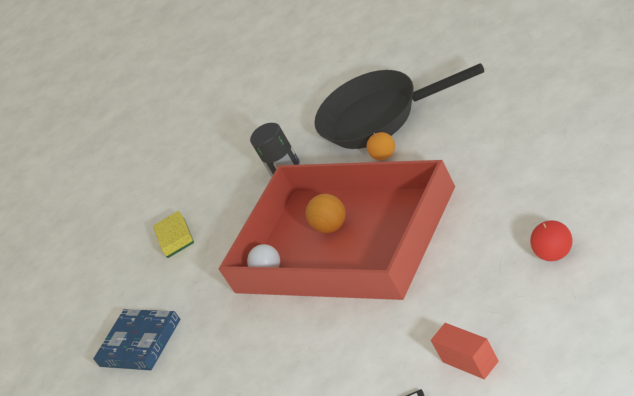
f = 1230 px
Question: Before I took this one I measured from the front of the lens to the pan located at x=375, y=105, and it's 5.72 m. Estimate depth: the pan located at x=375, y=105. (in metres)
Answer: 5.72 m

